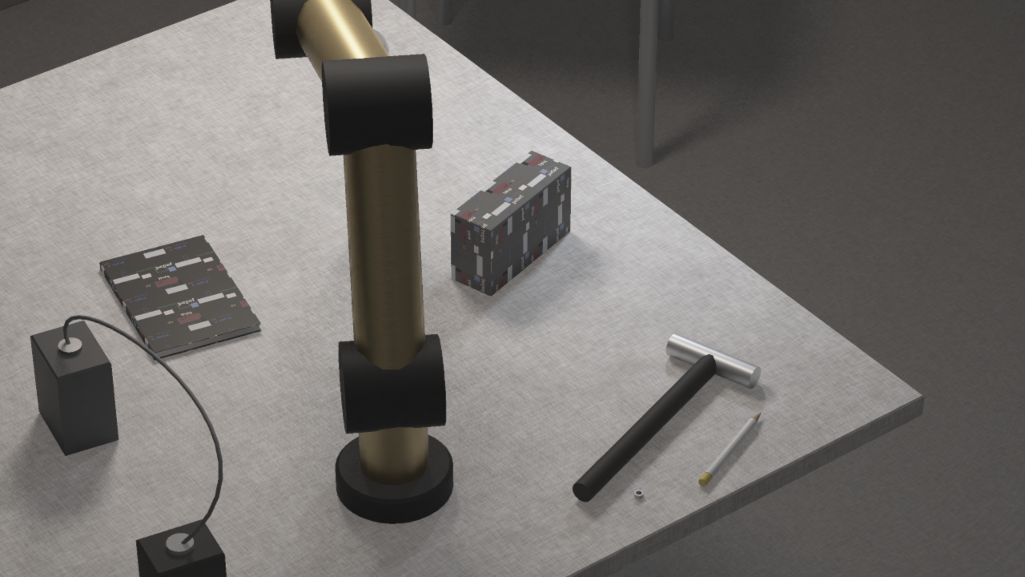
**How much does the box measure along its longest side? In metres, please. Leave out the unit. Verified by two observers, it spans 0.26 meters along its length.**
0.26

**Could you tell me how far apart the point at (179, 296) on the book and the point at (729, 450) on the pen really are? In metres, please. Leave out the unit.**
0.95

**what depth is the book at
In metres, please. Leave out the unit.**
5.02

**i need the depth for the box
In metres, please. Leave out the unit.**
5.01

